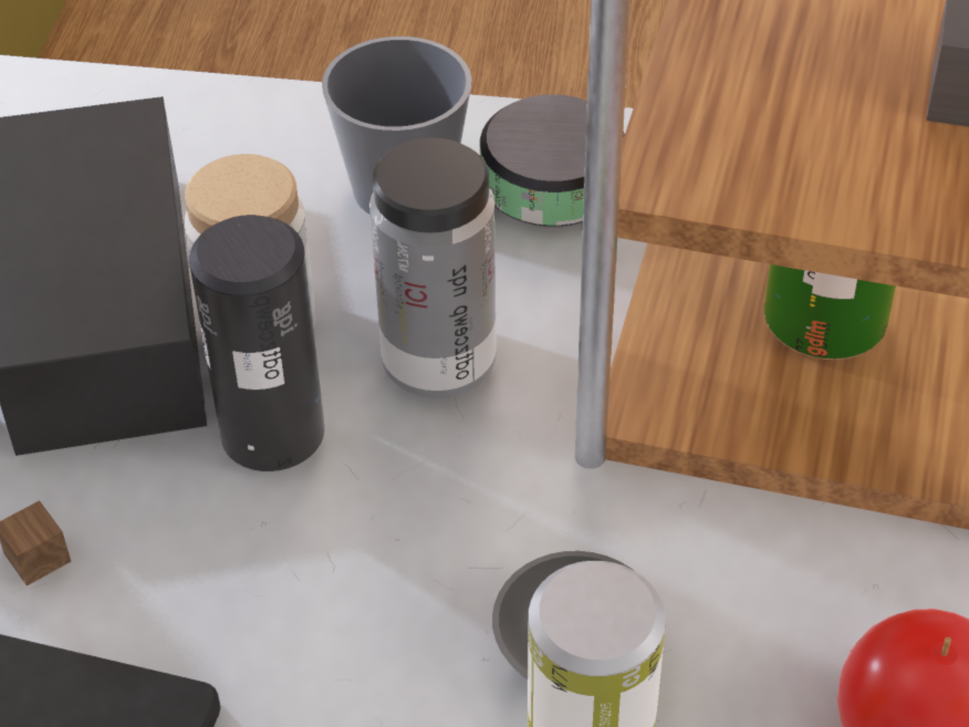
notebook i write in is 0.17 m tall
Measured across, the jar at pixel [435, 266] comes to 0.06 m.
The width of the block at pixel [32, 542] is 0.027 m.
